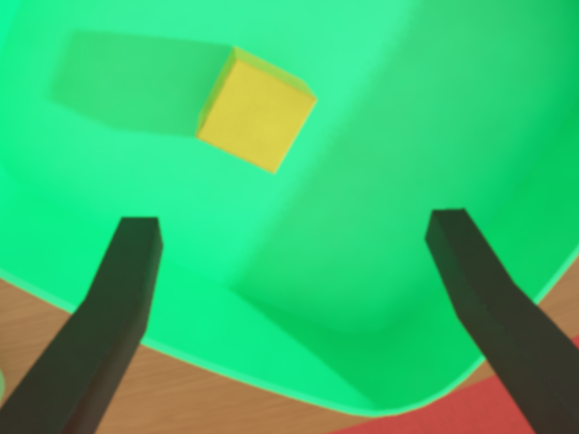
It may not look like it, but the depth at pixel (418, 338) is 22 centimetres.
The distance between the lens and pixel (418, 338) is 22 centimetres.
